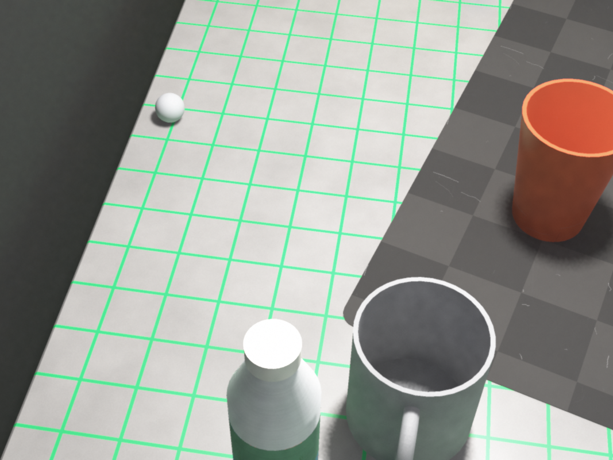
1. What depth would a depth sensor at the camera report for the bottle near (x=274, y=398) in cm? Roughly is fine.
The bottle near (x=274, y=398) sits about 48 cm away.
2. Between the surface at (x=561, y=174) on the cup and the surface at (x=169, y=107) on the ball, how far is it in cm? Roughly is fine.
About 34 cm, straight-line.
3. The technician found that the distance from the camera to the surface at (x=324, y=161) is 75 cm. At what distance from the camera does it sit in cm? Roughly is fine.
That's 75 cm.
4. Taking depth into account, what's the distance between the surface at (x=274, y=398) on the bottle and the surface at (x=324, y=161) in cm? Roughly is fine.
Straight line: 33 cm.
